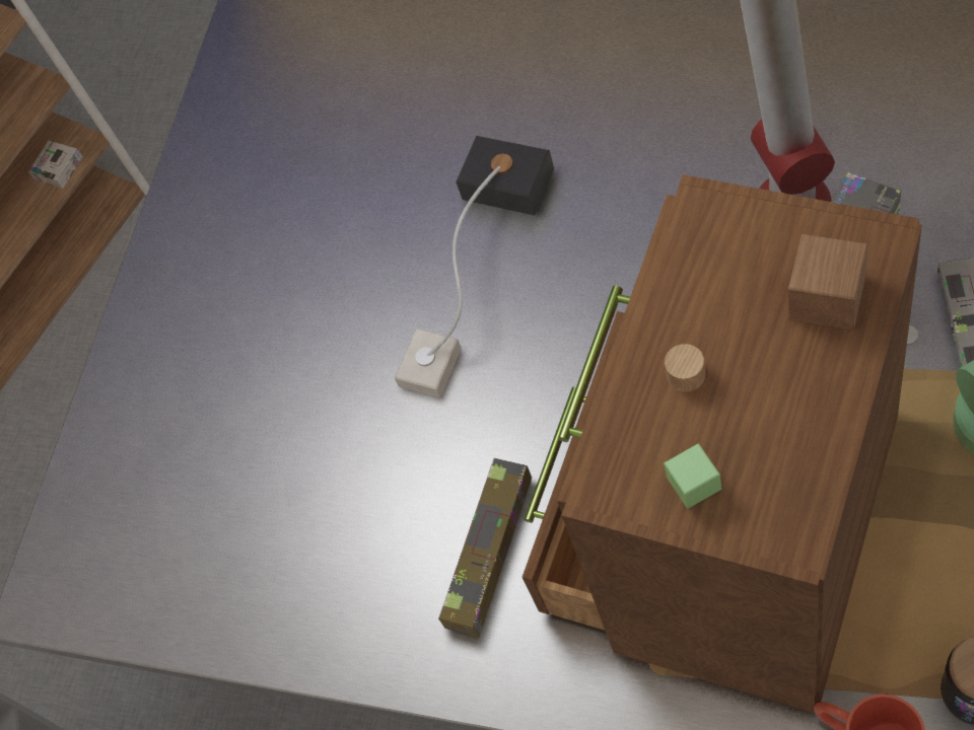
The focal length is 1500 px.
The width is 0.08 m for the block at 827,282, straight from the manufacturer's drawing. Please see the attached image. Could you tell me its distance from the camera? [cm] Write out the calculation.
Physical size = 8.0 cm, as given
Opposite edges: (791, 275), (862, 287)
Size in pixels = sqrt((862 - 791)^2 + (287 - 275)^2) = 72 px
Distance = focal length * physical size / size in pixels = 1500 * 8.0 / 72 = 166.7 cm
